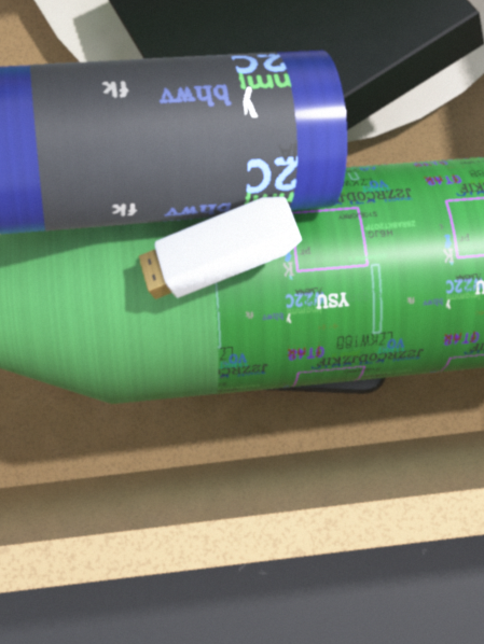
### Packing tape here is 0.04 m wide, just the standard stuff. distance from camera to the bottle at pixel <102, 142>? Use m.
0.27 m

